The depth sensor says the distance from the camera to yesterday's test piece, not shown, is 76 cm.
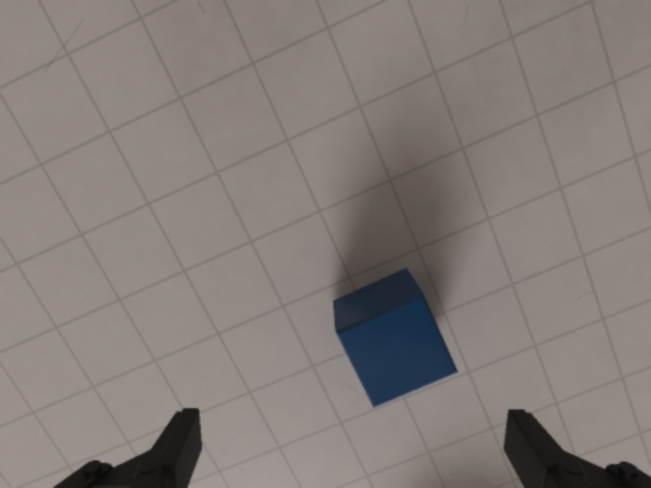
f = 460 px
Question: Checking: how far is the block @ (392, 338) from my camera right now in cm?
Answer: approximately 16.8 centimeters

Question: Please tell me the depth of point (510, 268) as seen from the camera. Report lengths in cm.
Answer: approximately 19.8 centimeters

